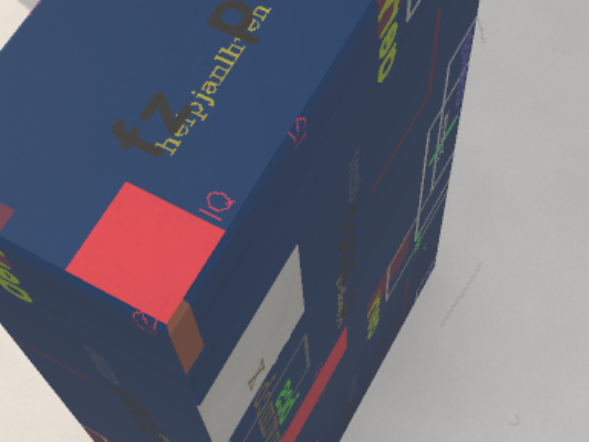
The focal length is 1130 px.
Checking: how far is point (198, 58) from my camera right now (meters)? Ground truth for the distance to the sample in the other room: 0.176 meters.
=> Around 0.135 meters
